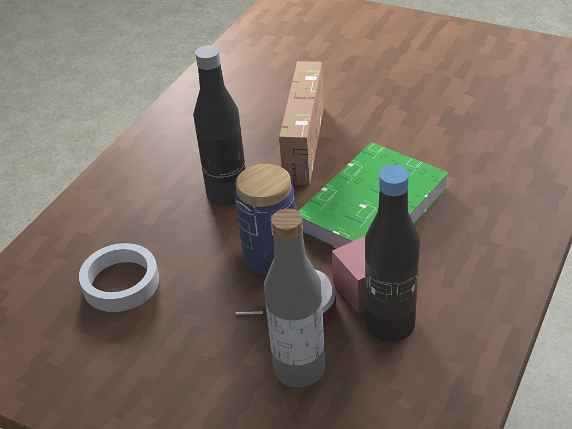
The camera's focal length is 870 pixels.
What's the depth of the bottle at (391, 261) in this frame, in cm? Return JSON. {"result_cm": 93}
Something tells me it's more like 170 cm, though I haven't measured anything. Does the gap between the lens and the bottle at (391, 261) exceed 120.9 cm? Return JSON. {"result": false}
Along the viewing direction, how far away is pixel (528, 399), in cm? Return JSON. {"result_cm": 181.2}
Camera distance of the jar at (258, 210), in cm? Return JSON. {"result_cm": 103.4}
